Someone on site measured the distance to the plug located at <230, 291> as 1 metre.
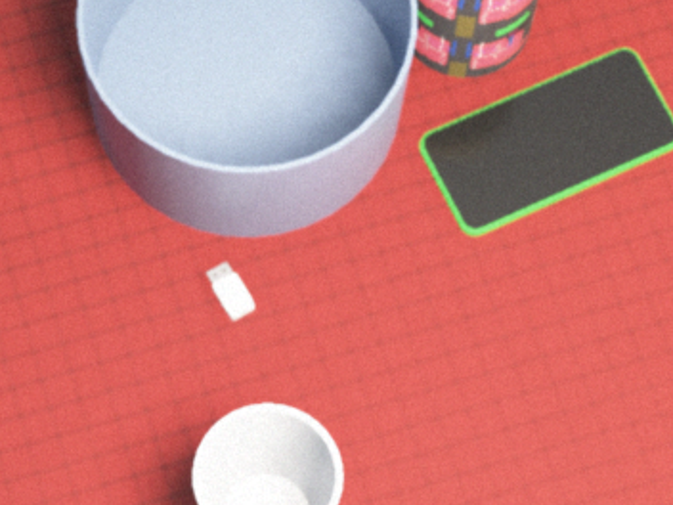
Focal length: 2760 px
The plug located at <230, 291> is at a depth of 1 metre.
